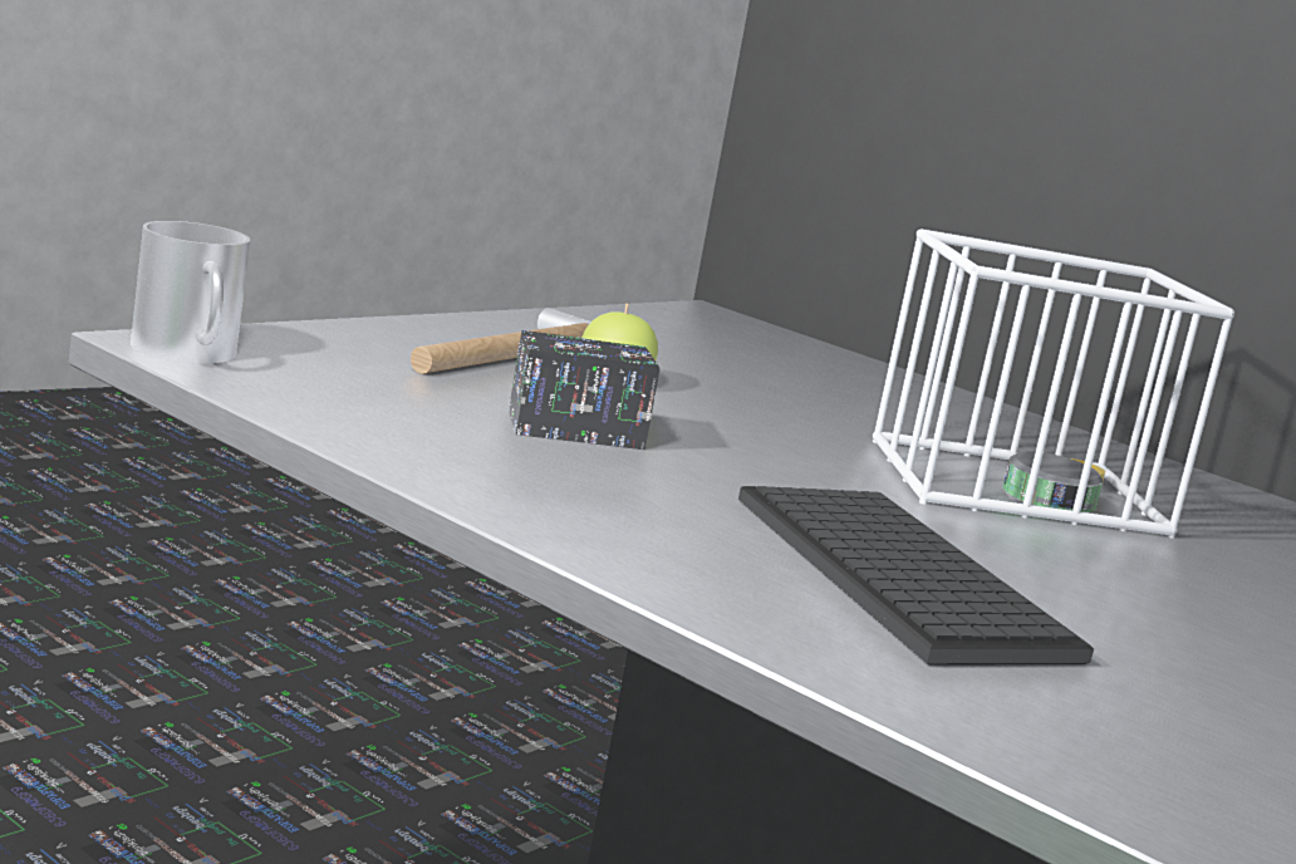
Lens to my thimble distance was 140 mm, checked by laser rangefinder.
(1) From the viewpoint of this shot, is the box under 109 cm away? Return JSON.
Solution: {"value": false}
